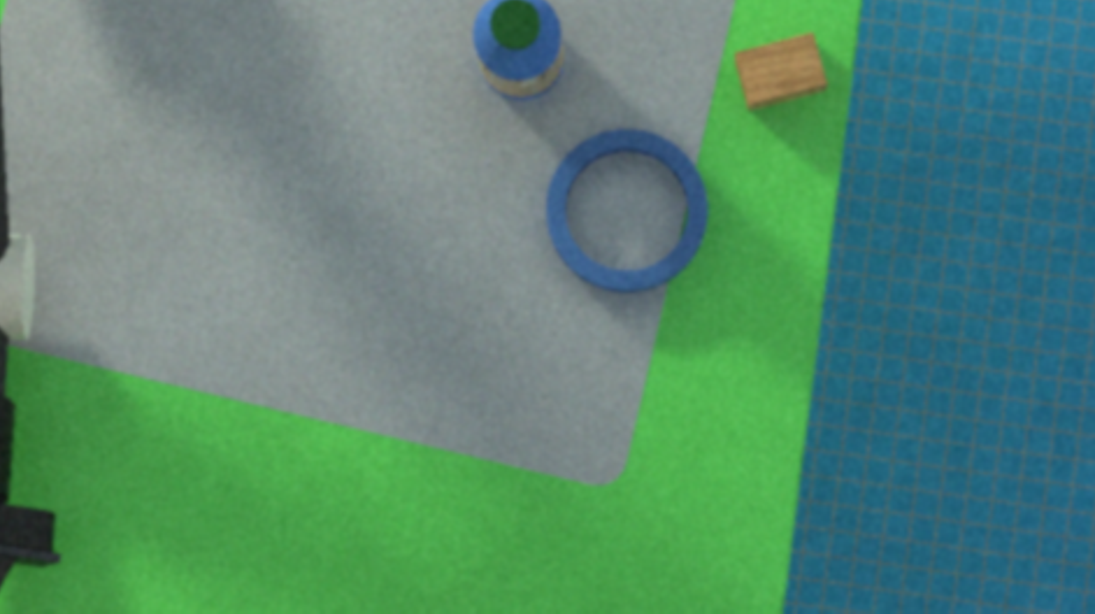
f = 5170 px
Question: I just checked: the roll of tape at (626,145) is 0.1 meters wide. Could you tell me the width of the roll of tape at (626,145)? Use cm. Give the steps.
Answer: True size ≈ 10.0 cm (given)
So the width is 10.0 cm.
